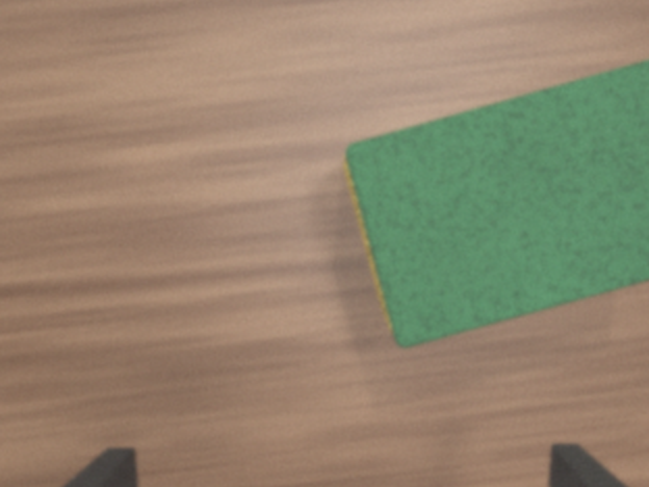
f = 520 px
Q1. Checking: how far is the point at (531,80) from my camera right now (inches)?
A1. 6.7in

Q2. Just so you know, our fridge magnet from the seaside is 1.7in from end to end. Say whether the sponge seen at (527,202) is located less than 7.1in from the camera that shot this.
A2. yes

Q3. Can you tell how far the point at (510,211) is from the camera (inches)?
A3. 5.2in

